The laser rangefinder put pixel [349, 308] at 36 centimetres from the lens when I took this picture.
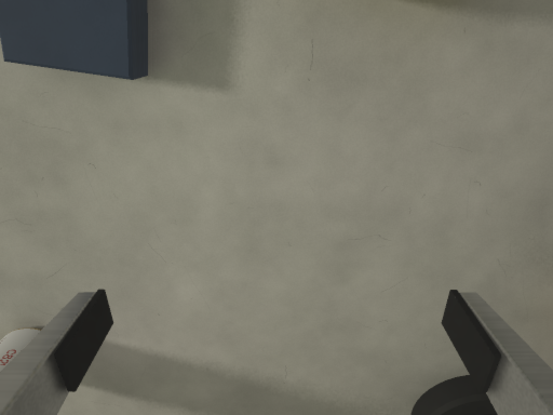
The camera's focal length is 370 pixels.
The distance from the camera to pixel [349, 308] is 36 centimetres.
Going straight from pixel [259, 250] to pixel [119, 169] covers 13.8 centimetres.
